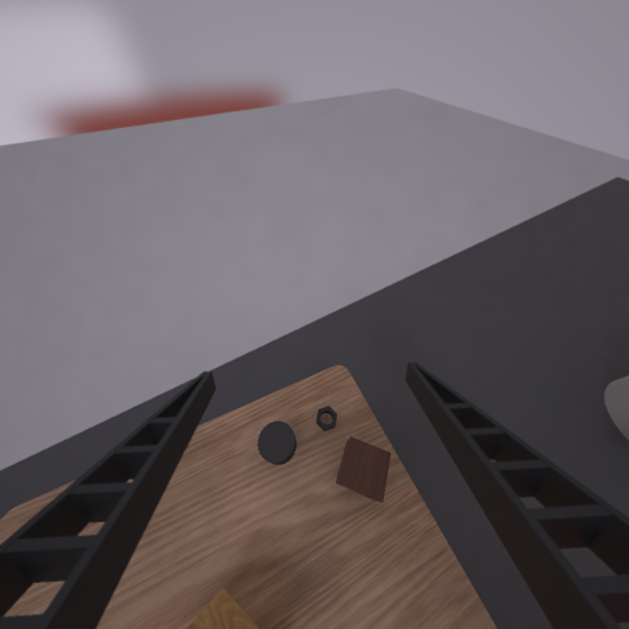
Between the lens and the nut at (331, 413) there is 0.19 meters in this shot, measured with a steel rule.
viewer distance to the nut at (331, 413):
0.19 meters
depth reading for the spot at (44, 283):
1.38 meters
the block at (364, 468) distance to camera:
0.15 meters
